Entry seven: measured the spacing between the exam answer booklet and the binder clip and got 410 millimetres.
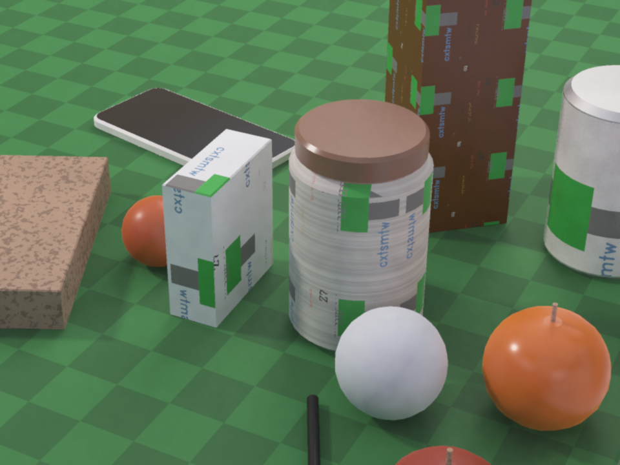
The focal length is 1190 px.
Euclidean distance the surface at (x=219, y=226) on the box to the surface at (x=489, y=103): 189 millimetres.
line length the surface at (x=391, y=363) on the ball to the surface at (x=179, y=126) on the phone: 348 millimetres.
